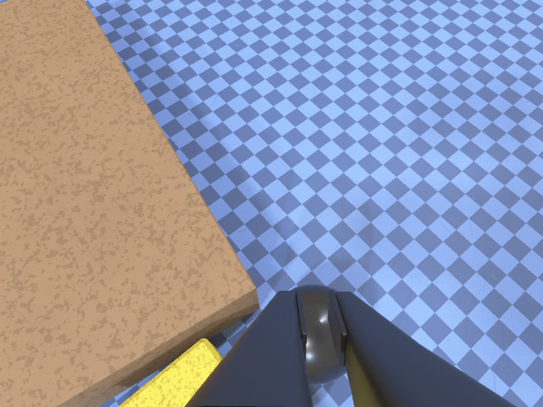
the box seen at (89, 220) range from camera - 19.1 cm
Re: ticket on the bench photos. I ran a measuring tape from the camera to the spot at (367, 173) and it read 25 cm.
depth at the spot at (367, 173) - 25 cm
